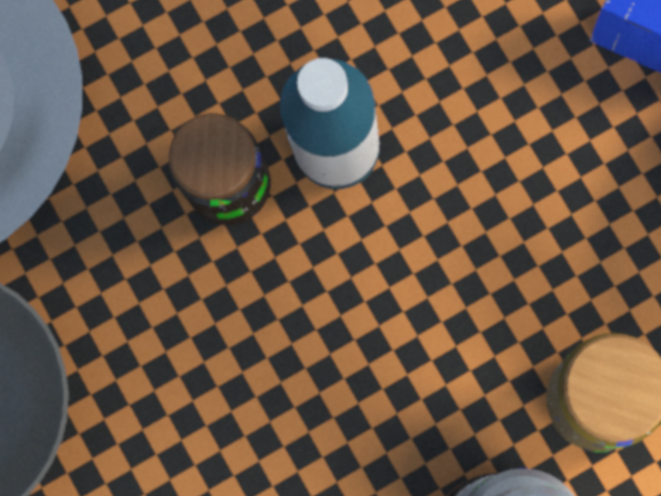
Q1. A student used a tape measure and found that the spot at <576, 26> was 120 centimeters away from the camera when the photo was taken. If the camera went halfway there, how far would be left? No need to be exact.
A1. Going by the figure you gave, it's 60 centimeters.

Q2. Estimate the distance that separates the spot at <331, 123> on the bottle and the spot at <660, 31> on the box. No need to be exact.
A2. 25 centimeters

